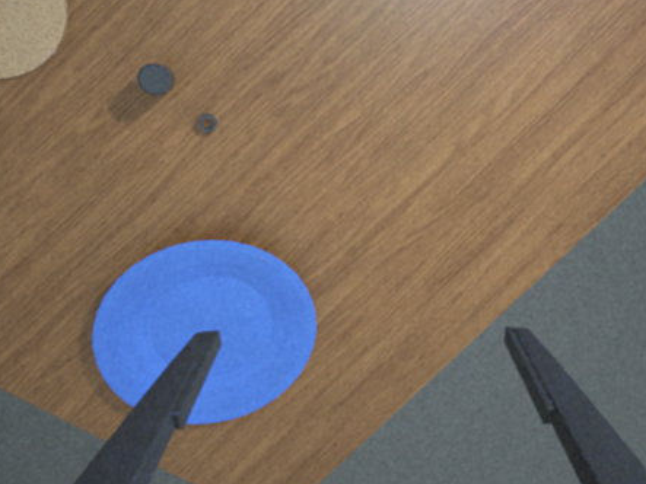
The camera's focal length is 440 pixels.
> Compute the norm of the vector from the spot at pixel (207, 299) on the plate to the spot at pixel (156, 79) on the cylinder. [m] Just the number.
0.187
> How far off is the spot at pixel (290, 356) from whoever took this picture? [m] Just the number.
0.429
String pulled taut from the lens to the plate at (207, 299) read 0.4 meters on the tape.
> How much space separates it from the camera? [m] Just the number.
0.4
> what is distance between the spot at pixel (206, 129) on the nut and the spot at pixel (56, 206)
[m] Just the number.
0.125
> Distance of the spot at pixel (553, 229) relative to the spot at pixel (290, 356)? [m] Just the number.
0.305
